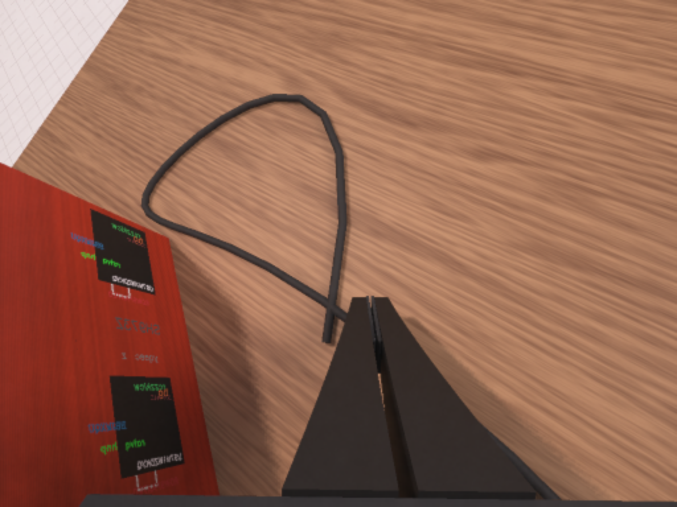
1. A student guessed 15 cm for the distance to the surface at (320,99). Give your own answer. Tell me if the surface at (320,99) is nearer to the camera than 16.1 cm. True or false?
false
